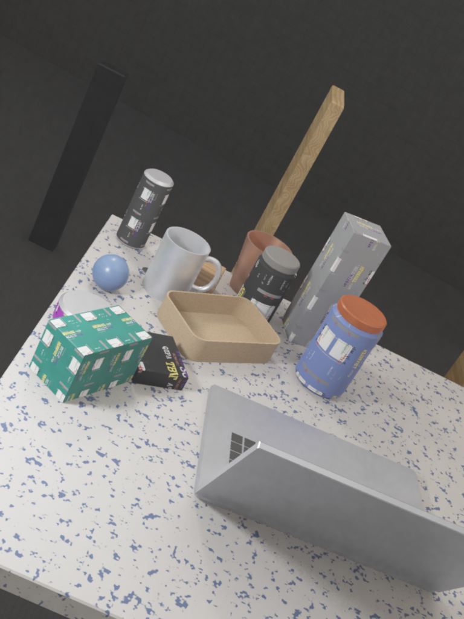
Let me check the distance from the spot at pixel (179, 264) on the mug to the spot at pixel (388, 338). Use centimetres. 251.5 cm
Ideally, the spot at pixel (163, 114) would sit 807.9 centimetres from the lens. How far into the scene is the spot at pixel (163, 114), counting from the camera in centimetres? 459.2 cm
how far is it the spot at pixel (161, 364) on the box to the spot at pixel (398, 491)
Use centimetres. 38 cm
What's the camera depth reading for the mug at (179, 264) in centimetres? 132.5 cm
